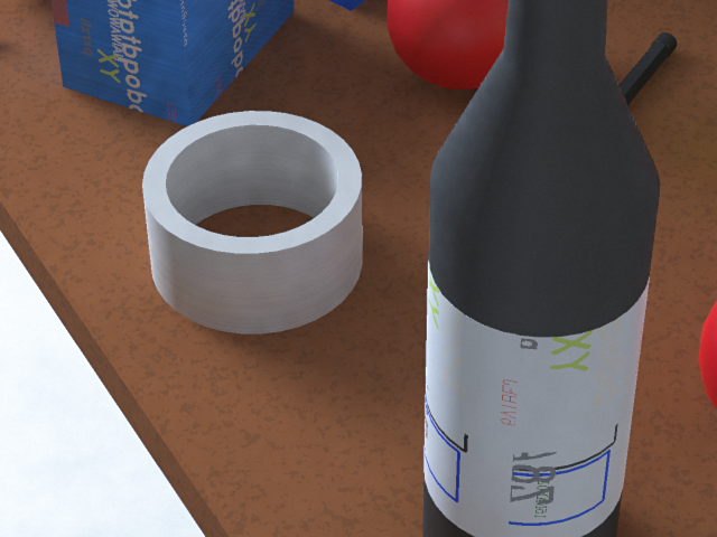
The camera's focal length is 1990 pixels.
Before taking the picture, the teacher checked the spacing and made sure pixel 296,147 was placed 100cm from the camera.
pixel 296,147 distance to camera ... 100cm
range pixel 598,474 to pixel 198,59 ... 38cm
